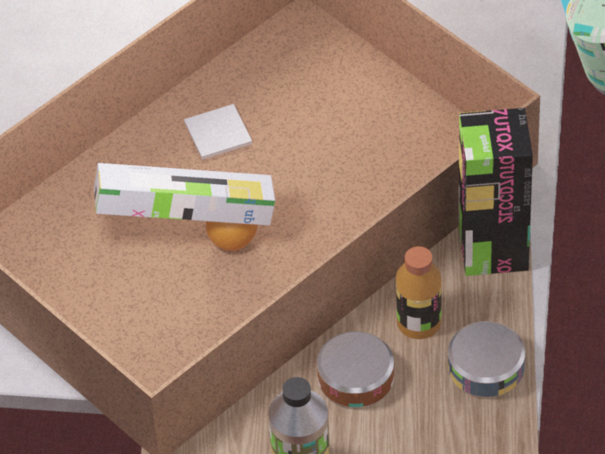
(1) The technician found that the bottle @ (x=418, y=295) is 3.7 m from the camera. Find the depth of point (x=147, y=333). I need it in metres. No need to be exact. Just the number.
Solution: 3.8
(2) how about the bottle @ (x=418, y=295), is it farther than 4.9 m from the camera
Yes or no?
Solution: No
